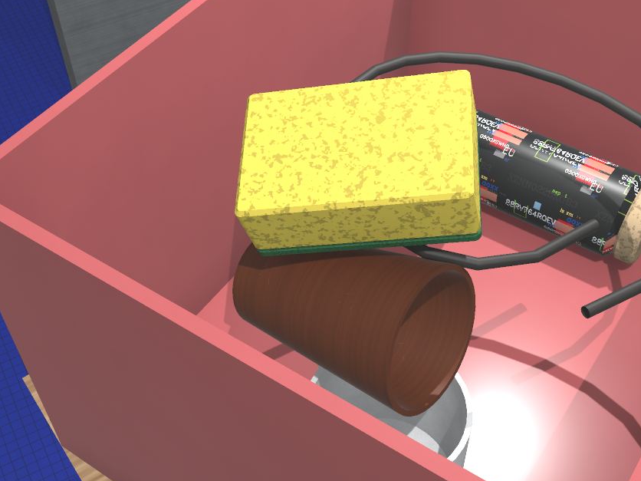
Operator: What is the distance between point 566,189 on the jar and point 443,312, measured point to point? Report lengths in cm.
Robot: About 18.4 centimeters.
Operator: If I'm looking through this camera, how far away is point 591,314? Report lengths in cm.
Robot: I'd estimate 43.3 centimeters.
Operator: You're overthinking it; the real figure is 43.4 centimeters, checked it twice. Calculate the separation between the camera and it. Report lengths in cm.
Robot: It's 43.4 centimeters.
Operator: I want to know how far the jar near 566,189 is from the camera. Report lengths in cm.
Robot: It's 61.8 centimeters away.
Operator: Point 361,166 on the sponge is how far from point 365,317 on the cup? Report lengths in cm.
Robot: I get 7 centimeters.
